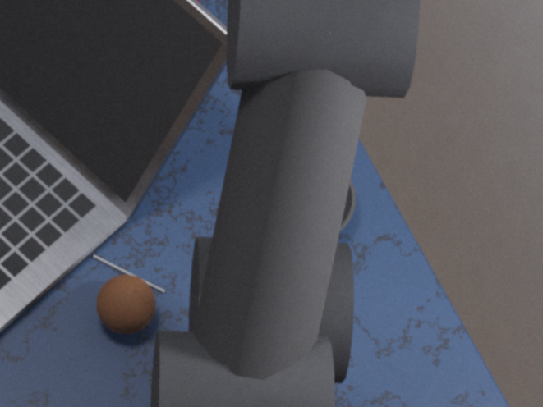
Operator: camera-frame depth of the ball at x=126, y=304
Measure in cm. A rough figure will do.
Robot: The camera is 202 cm from the ball at x=126, y=304.
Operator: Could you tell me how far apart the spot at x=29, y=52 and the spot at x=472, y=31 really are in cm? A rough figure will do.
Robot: About 64 cm apart.
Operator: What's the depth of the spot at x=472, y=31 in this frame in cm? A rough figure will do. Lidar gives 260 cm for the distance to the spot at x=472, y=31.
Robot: The stated value is 260 cm.
